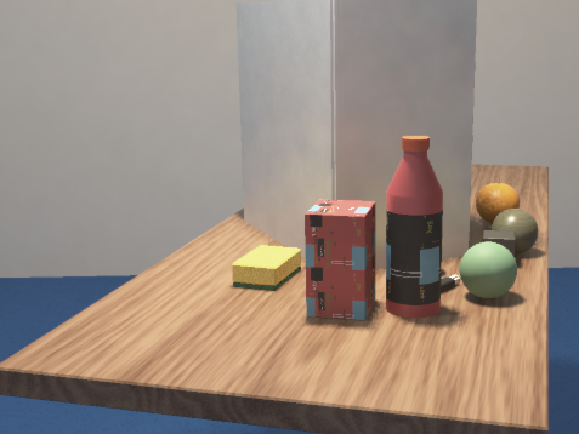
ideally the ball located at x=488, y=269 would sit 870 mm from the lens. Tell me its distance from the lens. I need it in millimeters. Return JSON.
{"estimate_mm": 939}
